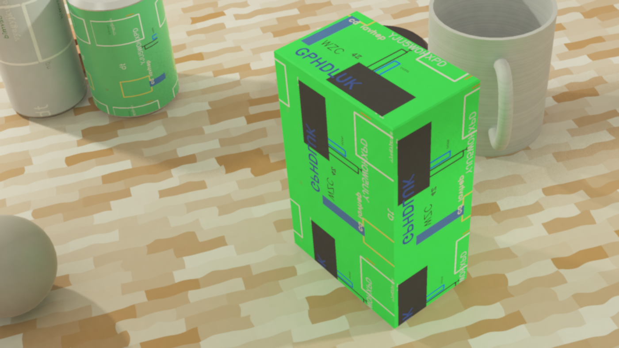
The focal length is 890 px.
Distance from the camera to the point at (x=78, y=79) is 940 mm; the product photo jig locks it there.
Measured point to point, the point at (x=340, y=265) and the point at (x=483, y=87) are 212 mm apart.
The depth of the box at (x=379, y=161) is 599 mm.
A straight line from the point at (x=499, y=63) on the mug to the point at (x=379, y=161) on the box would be 220 mm long.
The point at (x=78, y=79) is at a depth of 940 mm.
